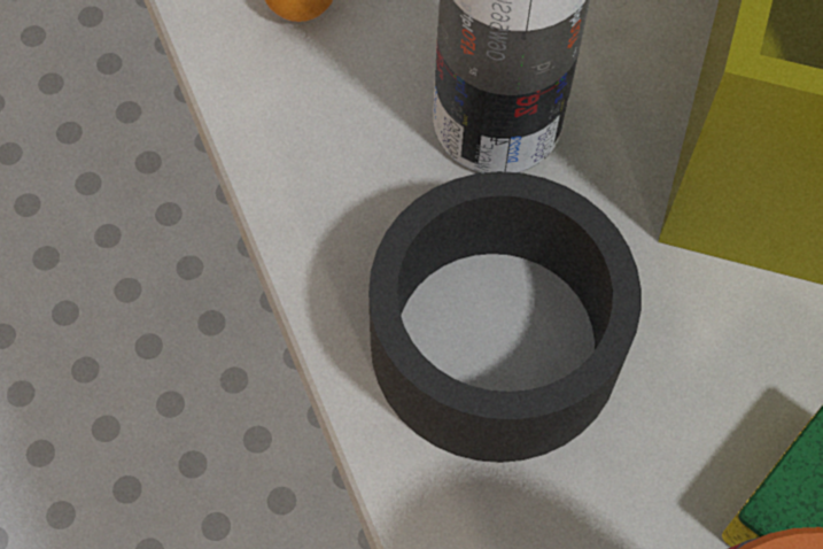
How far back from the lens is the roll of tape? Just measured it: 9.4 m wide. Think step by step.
9.4 m can't be right, so I'll go by the picture.
Physical span ≈ 9.4 cm
Endpoints: (370, 316), (639, 316)
Span in pixels = 639 - 370 = 269 px
Focal length ≈ 1410 px
Distance = focal length · physical span / span in pixels = 1410 · 9.4 / 269 = 49.3 cm
